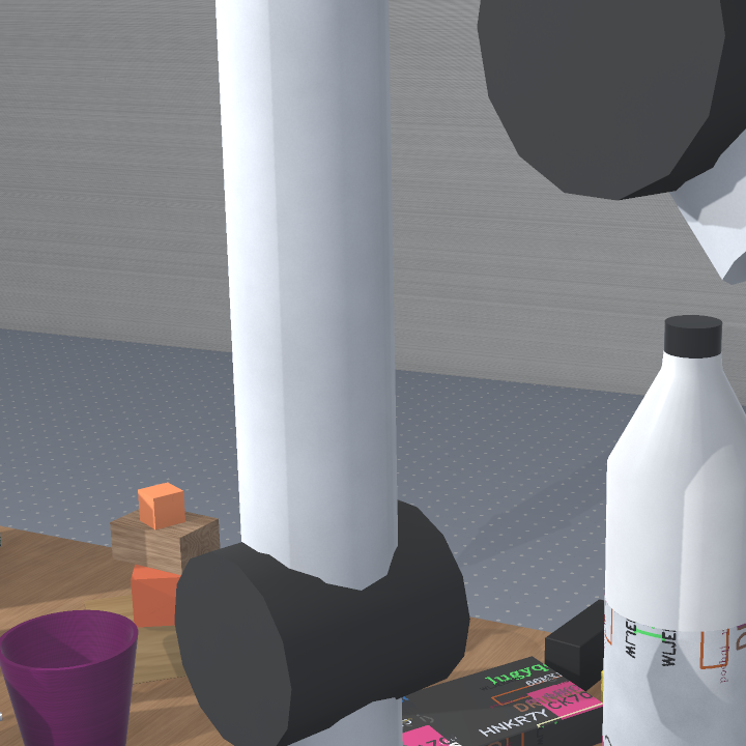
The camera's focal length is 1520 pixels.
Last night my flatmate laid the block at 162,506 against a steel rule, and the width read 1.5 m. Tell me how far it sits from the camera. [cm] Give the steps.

1.5 m can't be right, so I'll go by the picture.
Actual size ≈ 3.1 cm
Edge pixels: (139, 507), (183, 504)
Apparent size = sqrt((183 - 139)^2 + (507 - 504)^2) = 44 px
Distance = focal length * actual size / apparent size = 1520 * 3.1 / 44 = 107.1 cm
